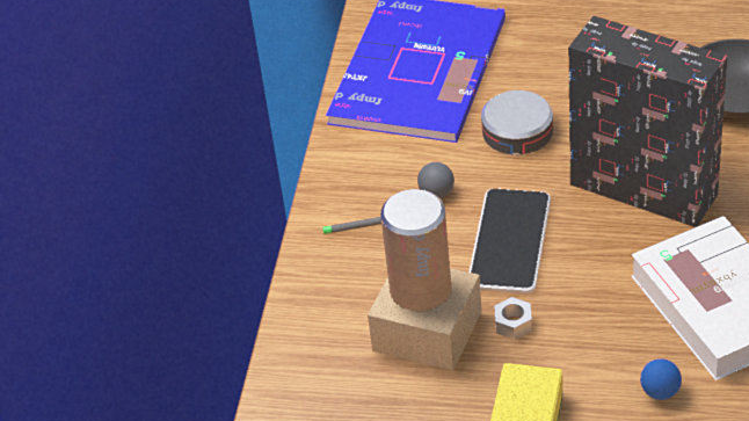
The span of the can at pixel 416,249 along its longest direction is 0.4 ft.
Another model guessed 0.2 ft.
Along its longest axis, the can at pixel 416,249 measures 0.4 ft.
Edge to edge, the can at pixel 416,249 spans 0.2 ft.
